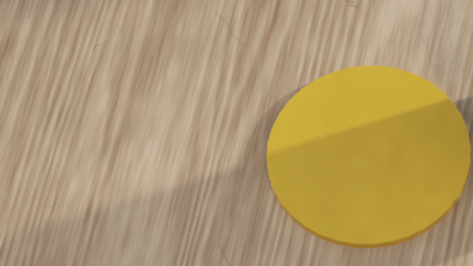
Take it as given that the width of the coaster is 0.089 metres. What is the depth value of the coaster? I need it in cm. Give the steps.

True size = 8.9 cm (your figure)
Edges: (266, 156), (469, 156)
Apparent size = 469 - 266 = 203 px
Focal length ≈ 2680 px
Depth = focal length × true size / apparent size = 2680 × 8.9 / 203 = 117.5 cm
